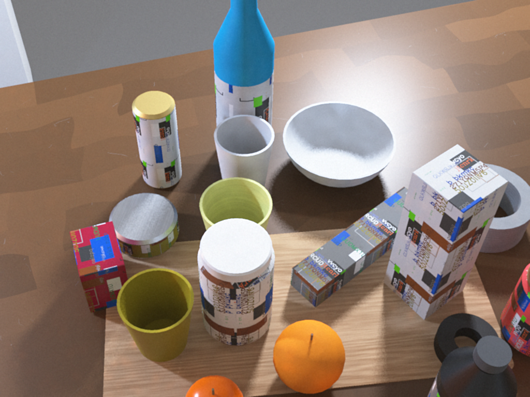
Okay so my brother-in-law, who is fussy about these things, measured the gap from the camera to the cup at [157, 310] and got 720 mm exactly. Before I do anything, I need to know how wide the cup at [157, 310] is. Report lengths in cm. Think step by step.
Depth ≈ 72.0 cm (from the question)
Edge pixels: (117, 308), (190, 319)
Size in pixels = √((190 - 117)² + (319 - 308)²) = 74 px
Focal length ≈ 690 px
True size = depth · size in pixels / focal length = 72.0 · 74 / 690 = 7.7 cm
